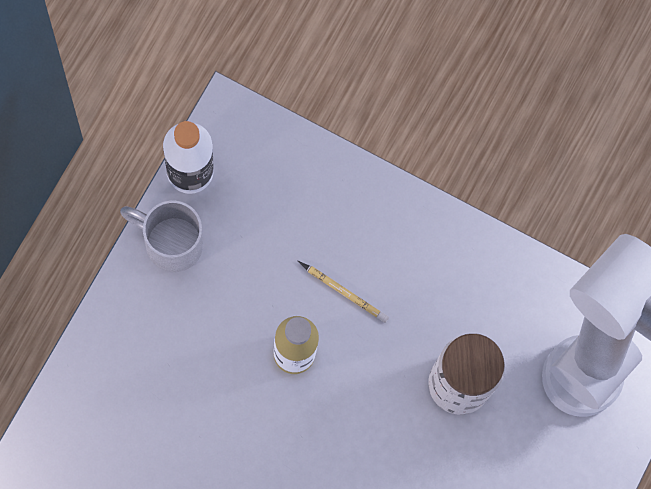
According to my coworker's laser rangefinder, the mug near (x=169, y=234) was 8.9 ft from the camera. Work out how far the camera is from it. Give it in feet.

8.9

